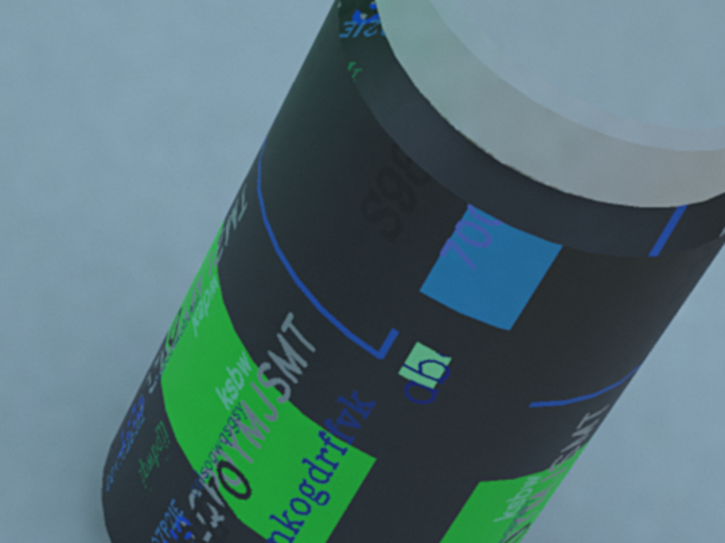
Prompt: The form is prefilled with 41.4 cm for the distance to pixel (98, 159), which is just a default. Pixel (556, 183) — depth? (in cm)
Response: 37.4 cm.

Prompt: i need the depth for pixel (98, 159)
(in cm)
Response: 51.9 cm.

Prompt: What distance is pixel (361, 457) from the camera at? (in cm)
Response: 41.1 cm.

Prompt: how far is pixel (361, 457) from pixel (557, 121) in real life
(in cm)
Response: 6.8 cm.

